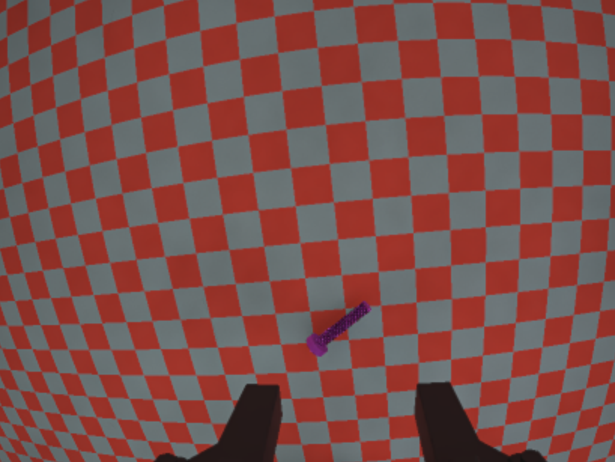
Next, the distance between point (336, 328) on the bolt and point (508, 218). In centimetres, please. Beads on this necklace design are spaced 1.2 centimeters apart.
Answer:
6.4 centimeters.
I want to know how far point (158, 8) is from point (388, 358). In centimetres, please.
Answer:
13.7 centimeters.
